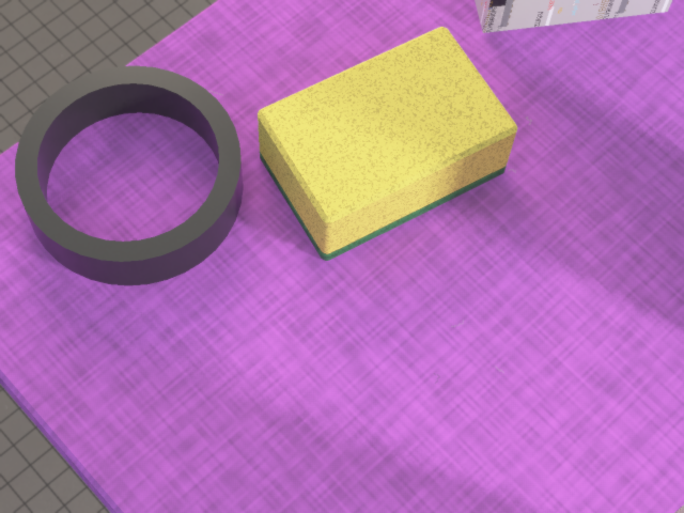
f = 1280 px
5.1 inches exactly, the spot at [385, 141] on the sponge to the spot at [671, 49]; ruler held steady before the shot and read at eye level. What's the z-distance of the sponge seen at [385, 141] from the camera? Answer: about 16.6 inches
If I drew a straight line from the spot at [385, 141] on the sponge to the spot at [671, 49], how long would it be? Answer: 5.1 inches
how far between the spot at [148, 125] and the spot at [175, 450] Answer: about 4.8 inches
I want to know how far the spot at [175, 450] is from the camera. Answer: about 16 inches
